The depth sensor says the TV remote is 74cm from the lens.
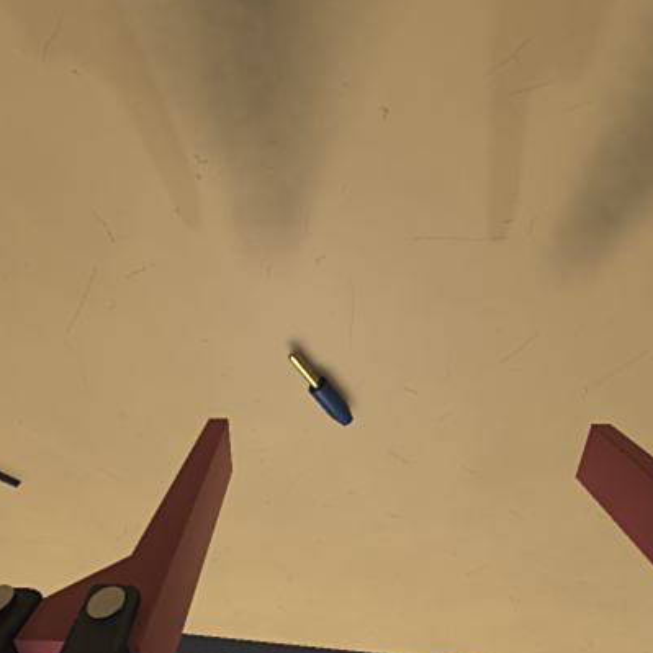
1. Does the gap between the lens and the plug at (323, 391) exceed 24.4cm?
No
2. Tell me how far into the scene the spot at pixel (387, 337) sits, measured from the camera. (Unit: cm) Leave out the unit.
16.3
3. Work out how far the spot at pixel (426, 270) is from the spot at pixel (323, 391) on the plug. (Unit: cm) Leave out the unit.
6
